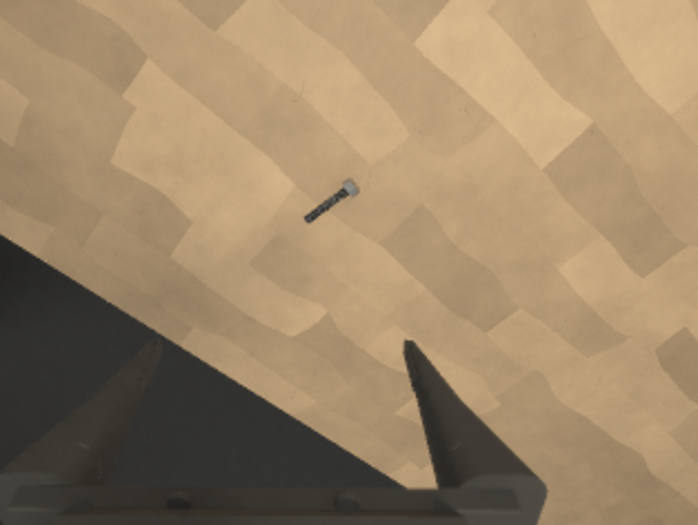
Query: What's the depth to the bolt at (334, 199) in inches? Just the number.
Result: 15.3
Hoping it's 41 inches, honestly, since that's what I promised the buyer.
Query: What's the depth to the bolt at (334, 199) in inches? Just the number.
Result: 15.3
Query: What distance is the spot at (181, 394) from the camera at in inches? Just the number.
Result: 58.2
